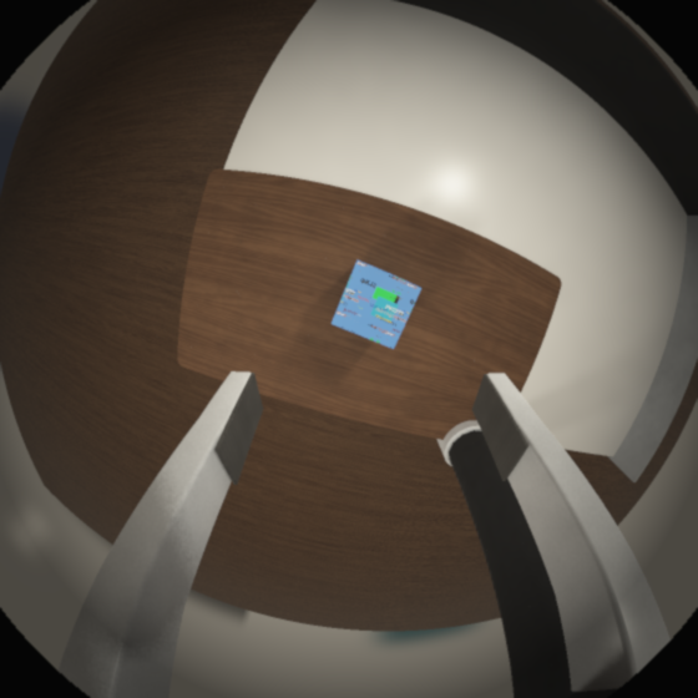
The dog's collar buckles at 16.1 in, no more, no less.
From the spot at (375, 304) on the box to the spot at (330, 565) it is 92.8 in.
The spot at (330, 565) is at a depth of 68.1 in.
